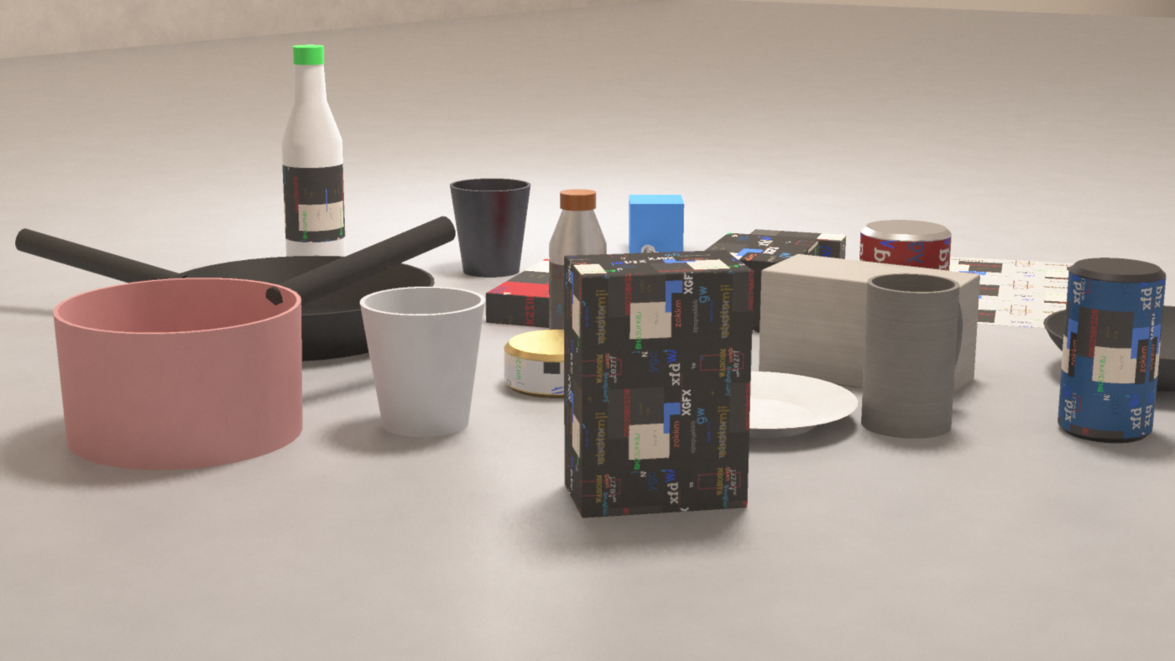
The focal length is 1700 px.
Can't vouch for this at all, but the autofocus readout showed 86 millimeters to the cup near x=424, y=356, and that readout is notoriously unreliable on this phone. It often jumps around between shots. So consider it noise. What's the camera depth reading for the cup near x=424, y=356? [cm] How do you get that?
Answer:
Actual size ≈ 7.4 cm
Opposite edges: (371, 361), (476, 361)
Size in the image = 476 - 371 = 105 px
Distance = focal length * actual size / size in the image = 1700 * 7.4 / 105 = 119.8 cm
